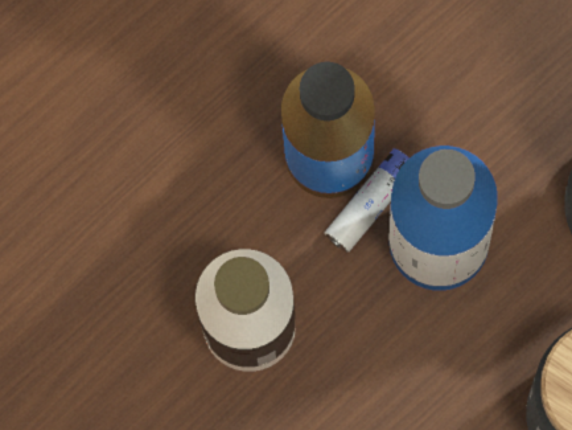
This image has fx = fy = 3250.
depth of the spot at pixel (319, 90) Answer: 1.76 m.
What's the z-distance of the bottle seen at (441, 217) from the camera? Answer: 1.76 m.
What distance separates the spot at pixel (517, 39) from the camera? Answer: 1.93 m.
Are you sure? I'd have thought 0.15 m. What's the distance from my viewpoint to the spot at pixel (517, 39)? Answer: 1.93 m.
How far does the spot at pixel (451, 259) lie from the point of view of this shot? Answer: 1.81 m.
